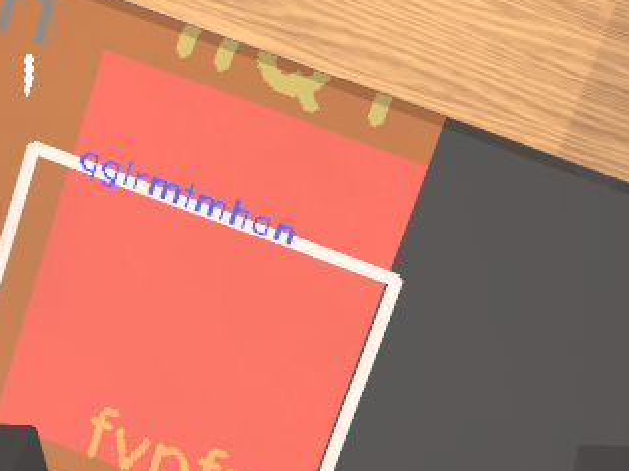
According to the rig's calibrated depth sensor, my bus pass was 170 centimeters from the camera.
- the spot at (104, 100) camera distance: 16.7 centimeters
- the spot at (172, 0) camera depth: 84.8 centimeters
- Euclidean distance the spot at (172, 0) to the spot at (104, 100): 71.7 centimeters
